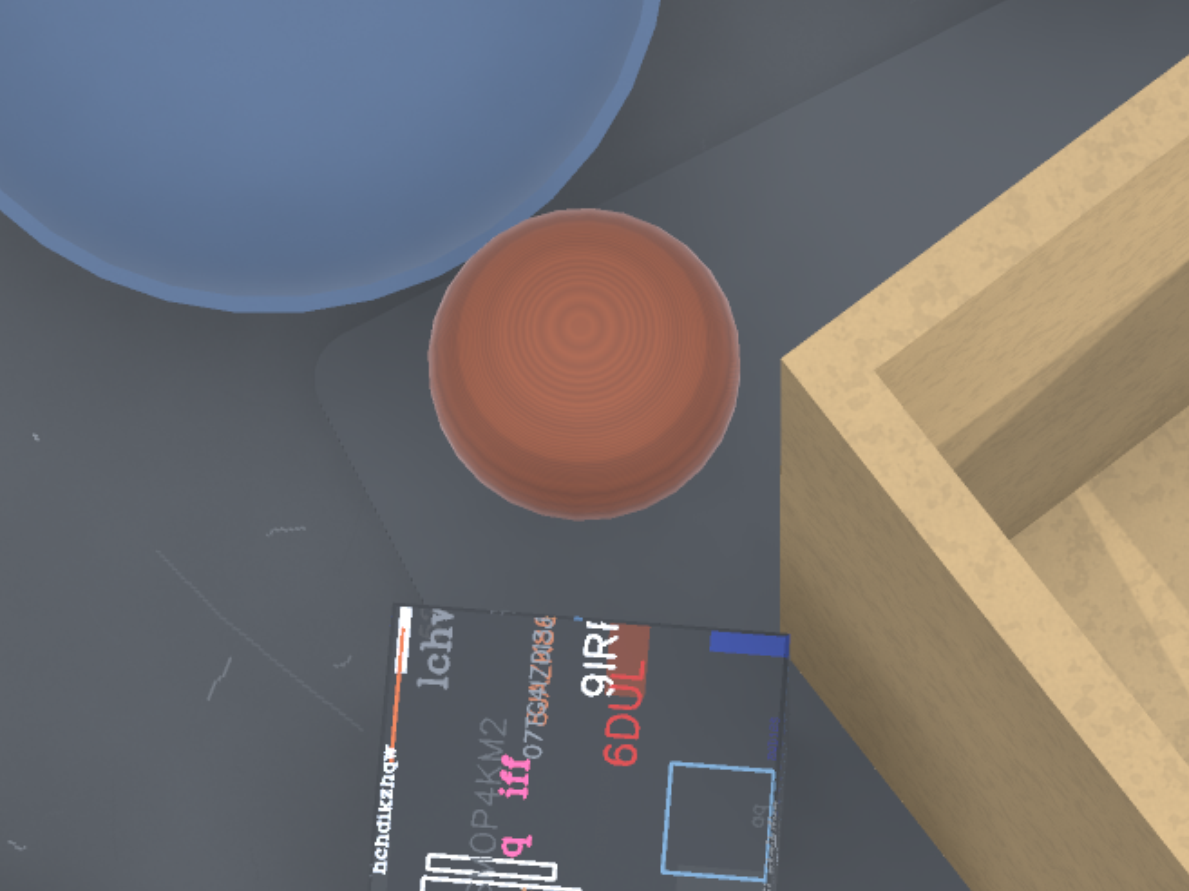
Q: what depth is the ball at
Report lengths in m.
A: 1.39 meters.
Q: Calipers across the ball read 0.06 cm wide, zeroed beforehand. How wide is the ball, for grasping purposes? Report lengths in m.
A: It looks closer to 0.06 meters, so I'd double-check that 0.06 cm.
